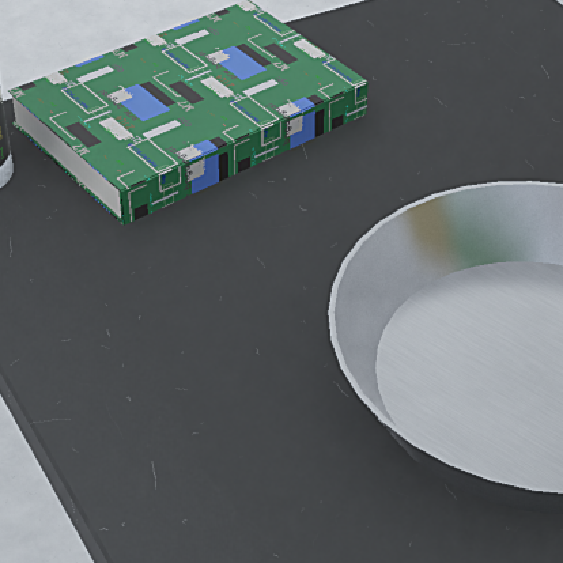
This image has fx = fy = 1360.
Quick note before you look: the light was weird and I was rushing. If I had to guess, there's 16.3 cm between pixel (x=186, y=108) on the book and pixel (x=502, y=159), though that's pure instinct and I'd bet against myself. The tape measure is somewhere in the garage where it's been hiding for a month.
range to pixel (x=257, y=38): 96.4 cm
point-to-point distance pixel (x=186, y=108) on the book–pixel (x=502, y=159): 21.2 cm
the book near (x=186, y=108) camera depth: 90 cm
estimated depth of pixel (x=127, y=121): 88.8 cm
